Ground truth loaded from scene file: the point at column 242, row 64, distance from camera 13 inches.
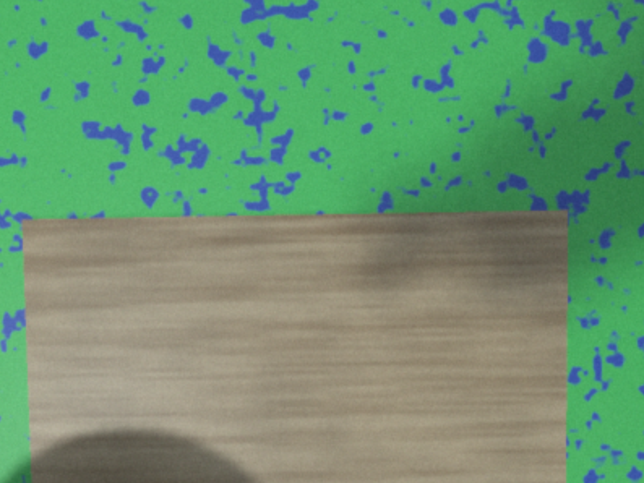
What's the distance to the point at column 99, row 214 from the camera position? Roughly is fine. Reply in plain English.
13 inches.
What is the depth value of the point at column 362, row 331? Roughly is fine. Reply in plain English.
13 inches from the camera.
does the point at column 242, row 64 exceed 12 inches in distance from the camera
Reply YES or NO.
YES
